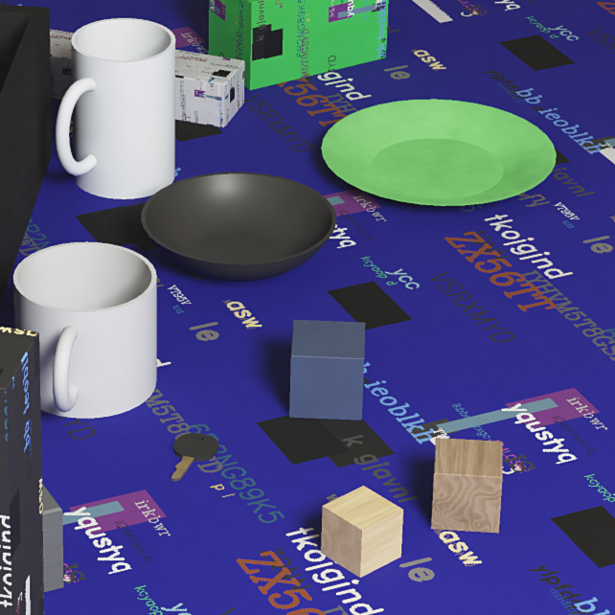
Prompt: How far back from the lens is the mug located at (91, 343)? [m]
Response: 1.97 m.

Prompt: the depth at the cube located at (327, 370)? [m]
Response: 1.98 m.

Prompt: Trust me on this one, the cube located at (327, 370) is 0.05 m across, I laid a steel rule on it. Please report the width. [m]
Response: 0.05 m.

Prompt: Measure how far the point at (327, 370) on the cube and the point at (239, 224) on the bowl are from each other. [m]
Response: 0.28 m.

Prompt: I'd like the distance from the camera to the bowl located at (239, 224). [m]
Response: 2.42 m.

